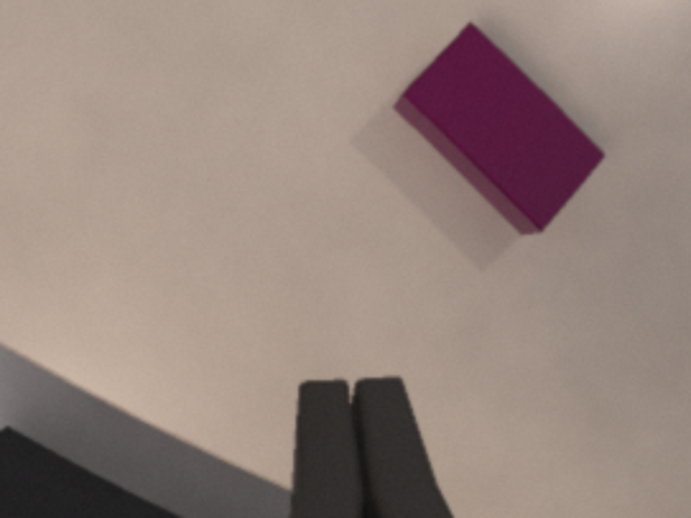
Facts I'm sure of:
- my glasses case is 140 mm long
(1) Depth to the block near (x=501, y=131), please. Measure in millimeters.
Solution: 282
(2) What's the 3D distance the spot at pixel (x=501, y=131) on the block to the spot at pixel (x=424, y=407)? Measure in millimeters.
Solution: 118
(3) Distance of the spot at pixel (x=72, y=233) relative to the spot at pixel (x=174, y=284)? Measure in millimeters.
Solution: 50
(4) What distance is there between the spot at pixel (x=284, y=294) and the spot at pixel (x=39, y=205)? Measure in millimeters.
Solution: 113
